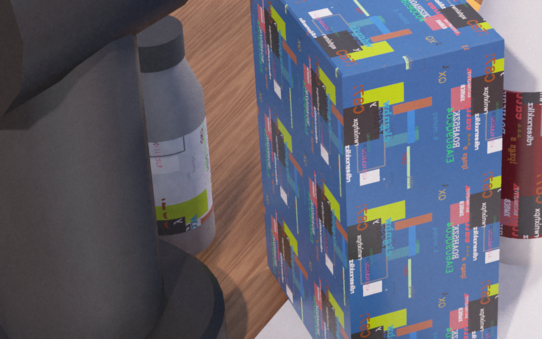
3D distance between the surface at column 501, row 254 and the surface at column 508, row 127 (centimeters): 6.8
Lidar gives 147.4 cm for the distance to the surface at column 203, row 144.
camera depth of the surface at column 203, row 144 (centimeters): 147.4
